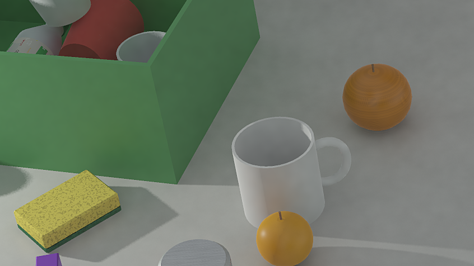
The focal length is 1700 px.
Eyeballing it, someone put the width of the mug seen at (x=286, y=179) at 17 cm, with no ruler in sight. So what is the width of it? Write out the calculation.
Distance: about 186.6 cm
Opposite edges: (237, 174), (350, 166)
Size in pixels = sqrt((350 - 237)^2 + (174 - 166)^2) = 113 px
Physical size = distance * size in pixels / focal length = 186.6 * 113 / 1700 = 12.4 cm
